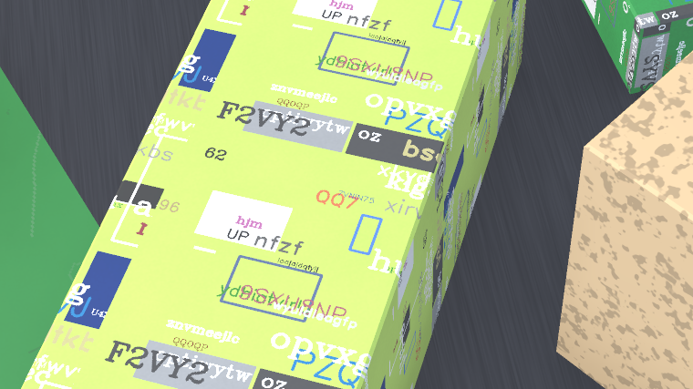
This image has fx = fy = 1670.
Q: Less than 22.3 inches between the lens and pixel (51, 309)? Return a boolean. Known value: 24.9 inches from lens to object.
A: false
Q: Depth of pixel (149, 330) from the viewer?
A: about 20 inches
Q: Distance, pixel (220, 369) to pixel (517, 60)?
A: about 9.5 inches
